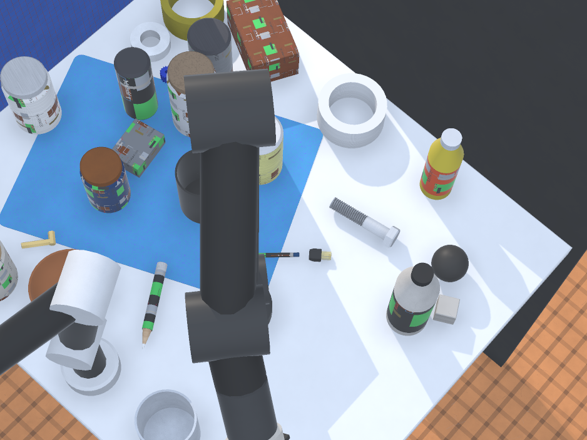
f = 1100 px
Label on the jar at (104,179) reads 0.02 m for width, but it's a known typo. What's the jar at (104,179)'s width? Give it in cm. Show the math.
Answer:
Distance from the camera ≈ 159.7 cm
Endpoints: (84, 186), (126, 172)
Size in the image = √((126 - 84)² + (186 - 172)²) = 44 px
Physical size = distance from the camera · size in the image / focal length = 159.7 · 44 / 1100 = 6.4 cm
